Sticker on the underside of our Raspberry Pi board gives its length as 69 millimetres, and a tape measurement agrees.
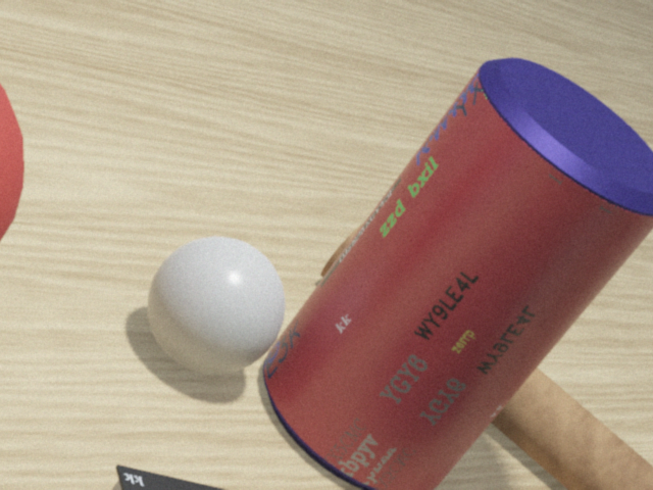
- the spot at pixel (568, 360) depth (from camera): 653 millimetres
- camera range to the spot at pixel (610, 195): 446 millimetres
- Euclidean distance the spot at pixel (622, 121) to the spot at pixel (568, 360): 179 millimetres
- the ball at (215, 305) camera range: 471 millimetres
